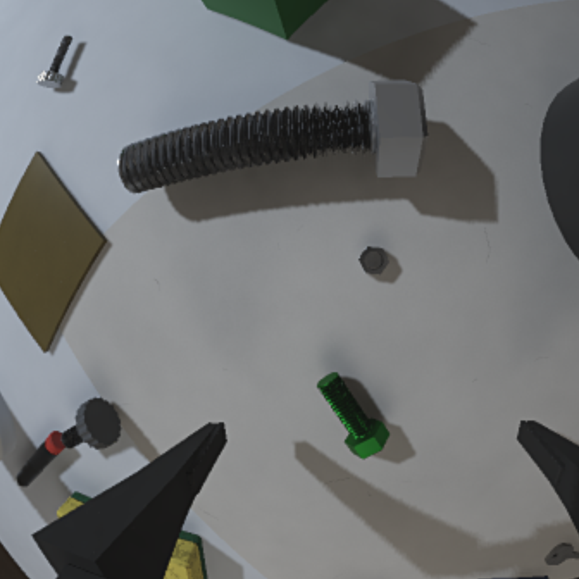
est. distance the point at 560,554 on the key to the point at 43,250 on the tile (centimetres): 34.7
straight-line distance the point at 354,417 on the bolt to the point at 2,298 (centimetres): 20.7
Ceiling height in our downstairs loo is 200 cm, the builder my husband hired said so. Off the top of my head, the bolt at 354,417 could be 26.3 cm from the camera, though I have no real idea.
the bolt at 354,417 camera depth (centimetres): 12.3
